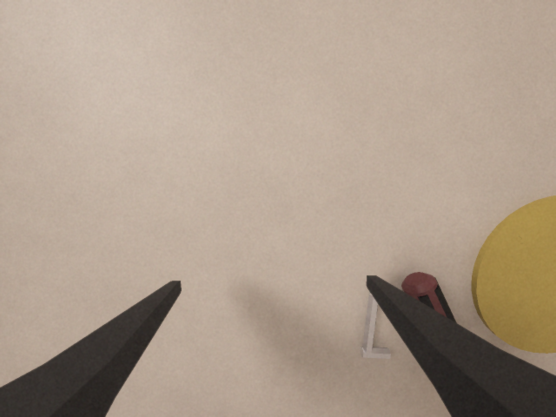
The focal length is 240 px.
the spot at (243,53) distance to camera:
12.8 centimeters
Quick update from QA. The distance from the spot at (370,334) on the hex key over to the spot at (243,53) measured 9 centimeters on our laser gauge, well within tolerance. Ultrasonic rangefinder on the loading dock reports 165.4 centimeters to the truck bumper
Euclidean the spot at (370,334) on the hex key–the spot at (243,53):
9 centimeters
